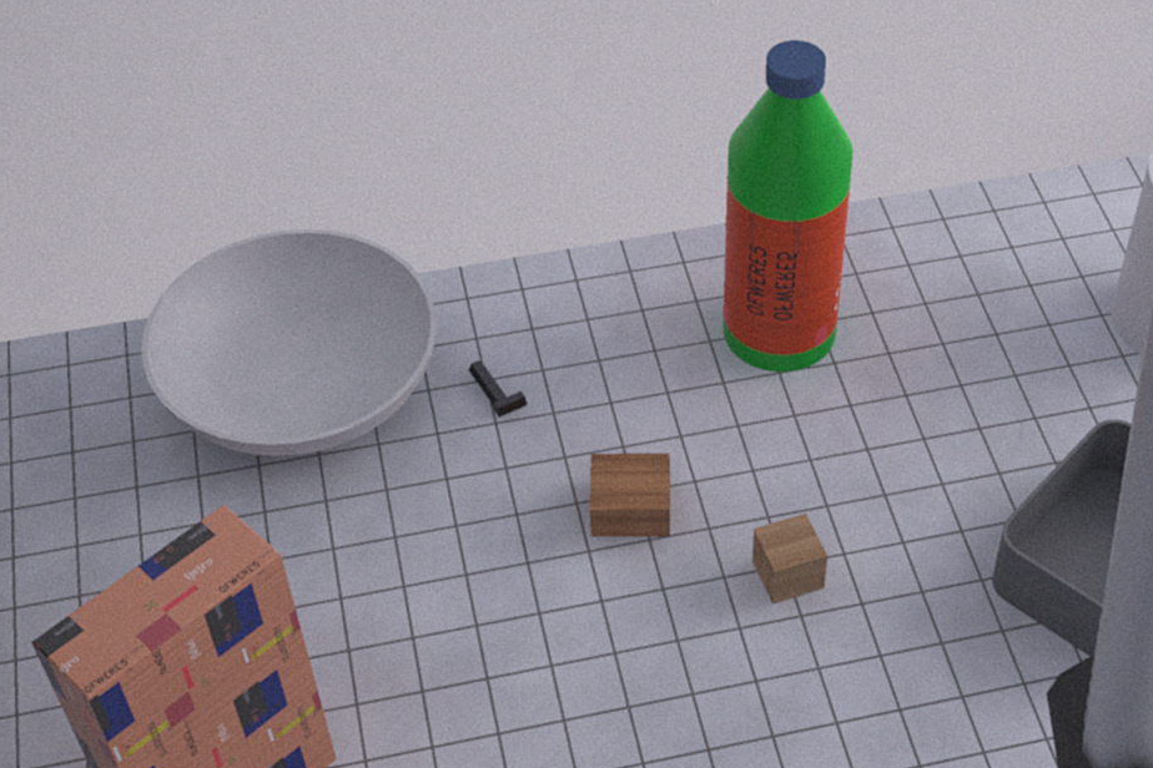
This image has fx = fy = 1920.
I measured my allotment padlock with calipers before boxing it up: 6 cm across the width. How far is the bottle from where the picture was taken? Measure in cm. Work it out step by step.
True span ≈ 6.4 cm
Edge pixels: (727, 203), (848, 208)
Span in the image = √((848 - 727)² + (208 - 203)²) = 121 px
Distance from the camera = focal length · true span / span in the image = 1920 · 6.4 / 121 = 101.6 cm
